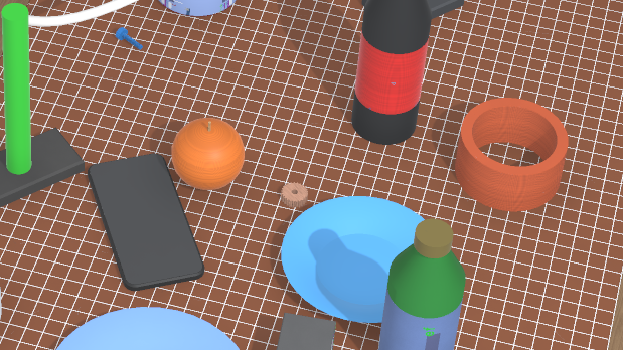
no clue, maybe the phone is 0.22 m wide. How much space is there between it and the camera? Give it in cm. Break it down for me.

Physical size: about 7.1 cm
Opposite edges: (107, 234), (182, 209)
Size in pixels = sqrt((182 - 107)^2 + (234 - 209)^2) = 79 px
Focal length: about 2260 px
Depth = focal length * physical size / size in pixels = 2260 * 7.1 / 79 = 203.1 cm
